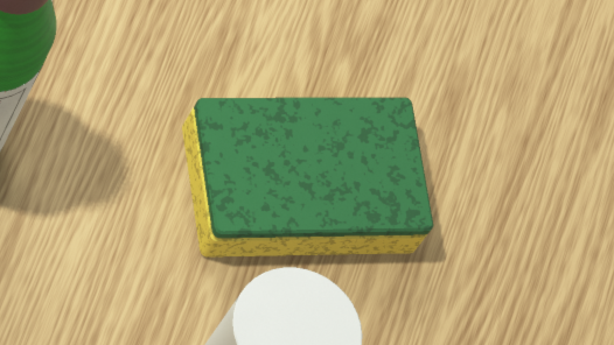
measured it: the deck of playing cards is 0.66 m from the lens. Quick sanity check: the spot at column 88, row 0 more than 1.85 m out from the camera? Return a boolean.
false
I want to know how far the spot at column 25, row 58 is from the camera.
about 1.26 m
